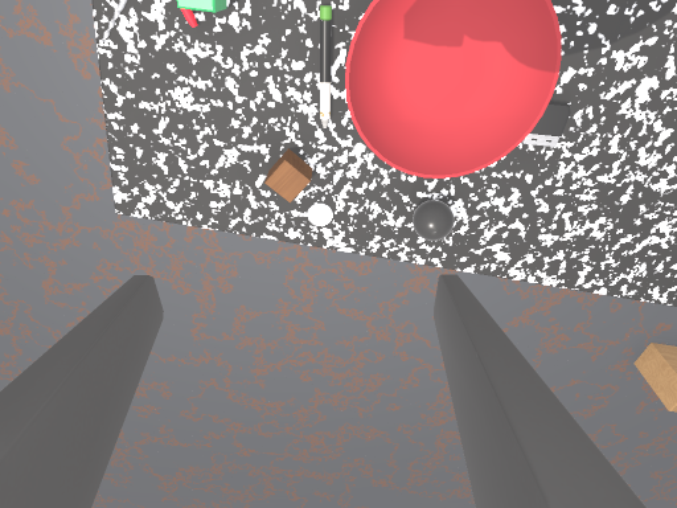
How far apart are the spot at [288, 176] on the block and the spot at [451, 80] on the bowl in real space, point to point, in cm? It's about 16.1 cm.
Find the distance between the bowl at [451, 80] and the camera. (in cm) Somewhere near 36.2 cm.
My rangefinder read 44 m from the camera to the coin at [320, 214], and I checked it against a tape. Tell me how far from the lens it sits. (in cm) I think there's been a mix-up: it looks like 43.7 cm, not 44 m.
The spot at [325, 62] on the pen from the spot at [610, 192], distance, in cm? It comes to 30.1 cm.
